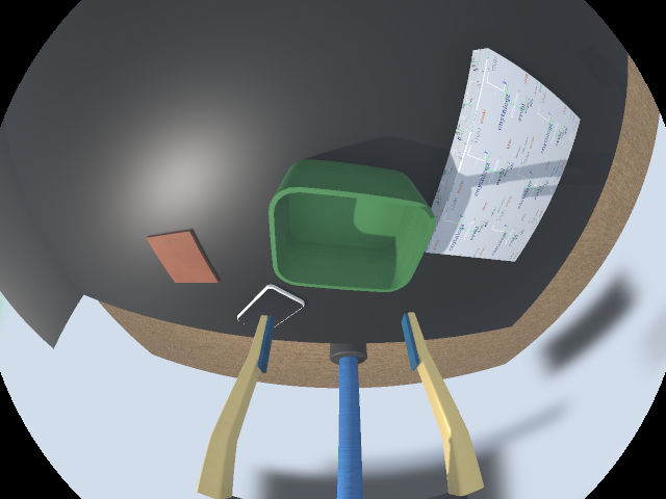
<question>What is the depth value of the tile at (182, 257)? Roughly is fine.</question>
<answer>29 cm</answer>
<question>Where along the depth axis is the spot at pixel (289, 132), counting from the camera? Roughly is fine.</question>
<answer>19 cm</answer>
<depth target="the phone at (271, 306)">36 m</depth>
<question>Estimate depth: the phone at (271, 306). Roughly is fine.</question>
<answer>It looks closer to 36 cm, so I'd double-check that 36 m.</answer>
